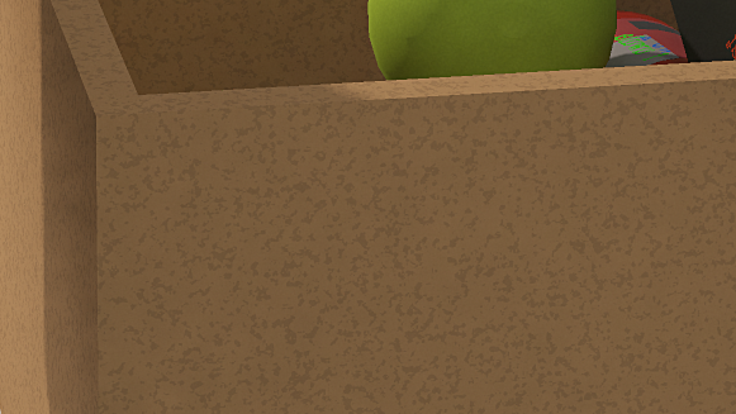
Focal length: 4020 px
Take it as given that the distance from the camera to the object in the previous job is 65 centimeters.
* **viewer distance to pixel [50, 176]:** 100.1 centimeters
